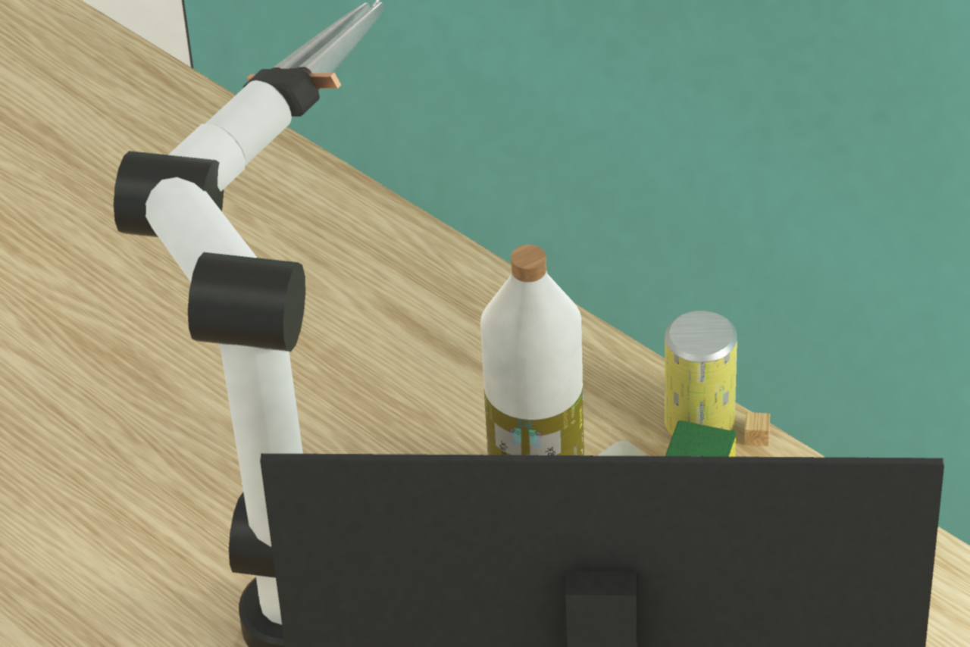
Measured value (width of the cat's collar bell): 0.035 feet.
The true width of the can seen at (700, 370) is 0.2 feet.
